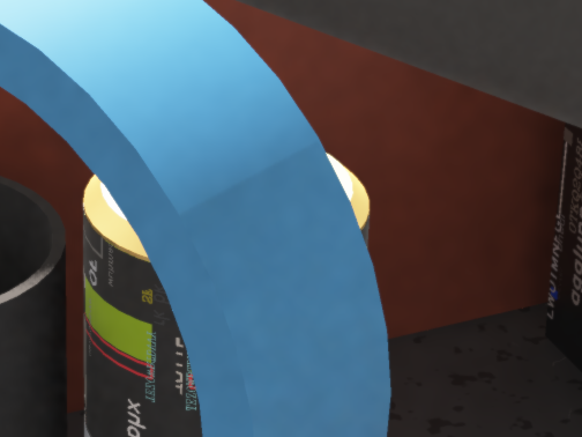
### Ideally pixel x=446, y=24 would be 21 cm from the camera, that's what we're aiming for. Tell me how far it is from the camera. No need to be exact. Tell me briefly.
Along the camera's viewing axis, pixel x=446, y=24 is 22 cm out.

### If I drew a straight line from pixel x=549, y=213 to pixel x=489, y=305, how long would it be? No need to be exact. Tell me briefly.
Measured point to point, pixel x=549, y=213 and pixel x=489, y=305 are 3 cm apart.

